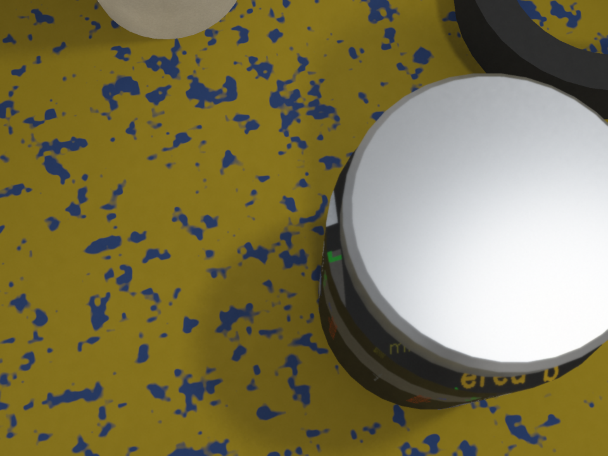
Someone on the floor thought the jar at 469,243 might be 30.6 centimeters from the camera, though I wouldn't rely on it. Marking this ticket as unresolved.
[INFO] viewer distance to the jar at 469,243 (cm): 15.4
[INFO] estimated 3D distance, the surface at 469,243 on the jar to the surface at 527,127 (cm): 3.1
